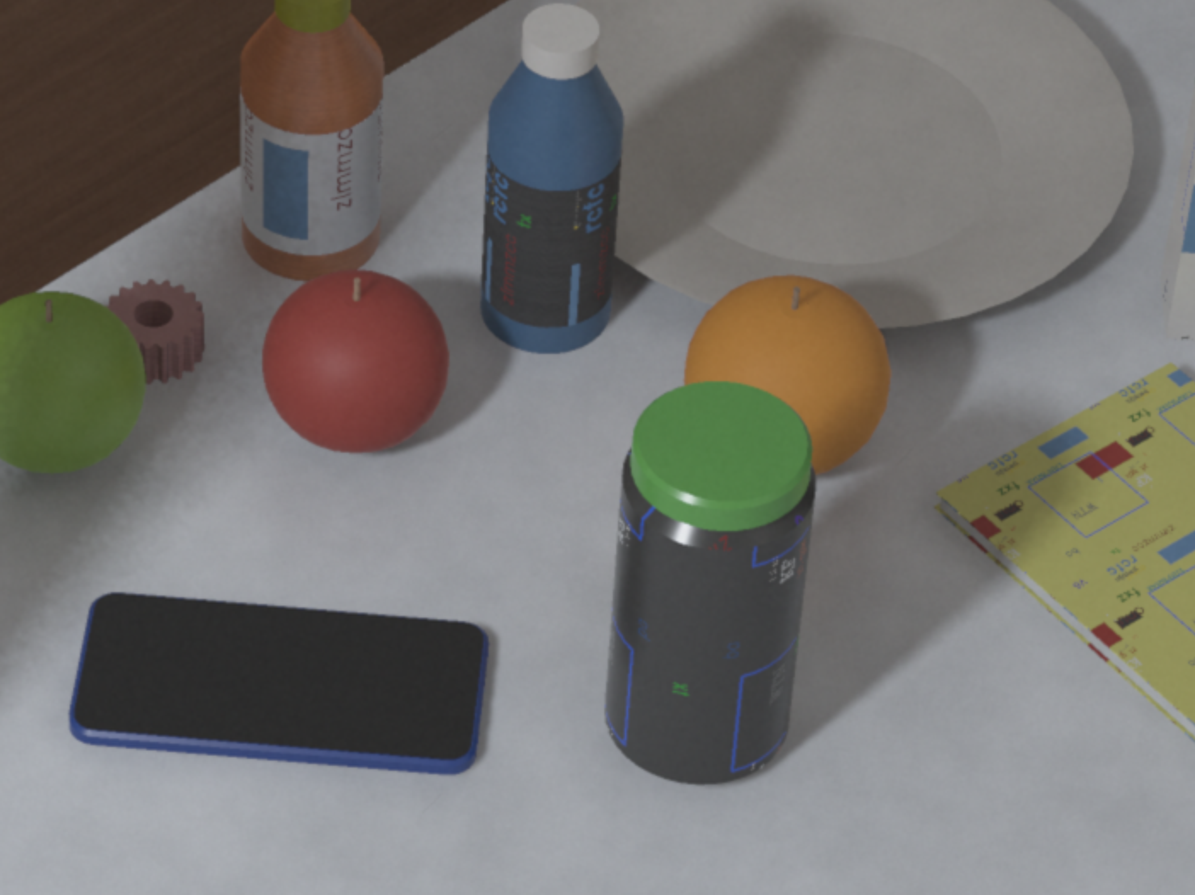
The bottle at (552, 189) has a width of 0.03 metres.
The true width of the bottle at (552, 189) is 0.03 metres.
